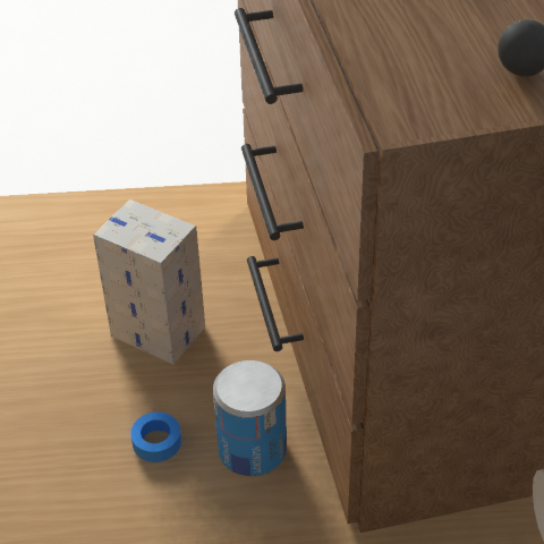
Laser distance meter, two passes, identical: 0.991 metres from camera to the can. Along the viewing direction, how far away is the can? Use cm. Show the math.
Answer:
Depth = 99.1 cm, as given
There's nothing to calculate: the depth is 99.1 cm.
